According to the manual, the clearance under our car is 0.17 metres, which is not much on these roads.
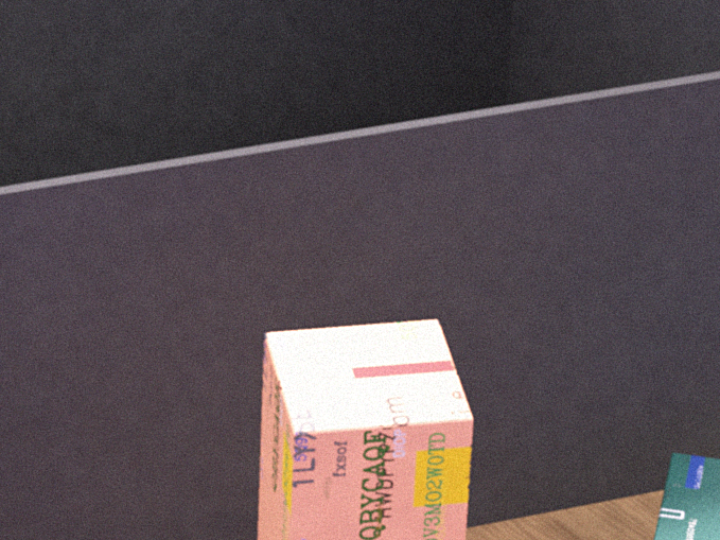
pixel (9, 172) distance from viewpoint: 2.1 metres
